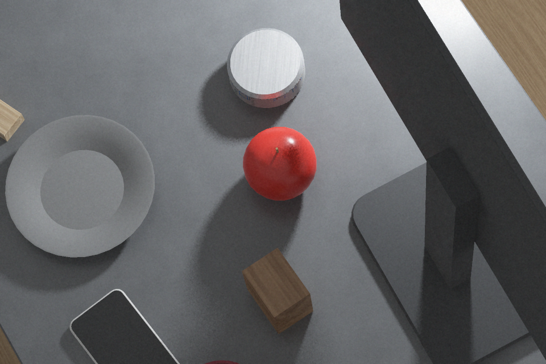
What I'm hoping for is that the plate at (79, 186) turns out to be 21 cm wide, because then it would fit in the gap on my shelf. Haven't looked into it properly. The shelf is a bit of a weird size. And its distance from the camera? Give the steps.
True size ≈ 16.3 cm
Endpoints: (5, 186), (154, 186)
Size in pixels = 154 − 5 = 149 px
Focal length ≈ 1870 px
Distance = focal length × true size / size in pixels = 1870 × 16.3 / 149 = 204.6 cm
